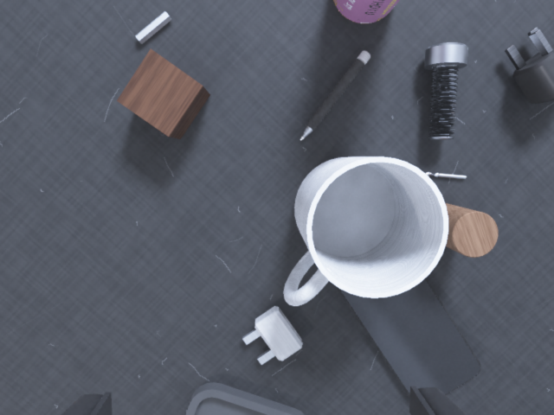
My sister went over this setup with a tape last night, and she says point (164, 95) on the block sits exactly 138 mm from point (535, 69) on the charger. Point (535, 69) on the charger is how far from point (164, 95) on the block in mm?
138 mm
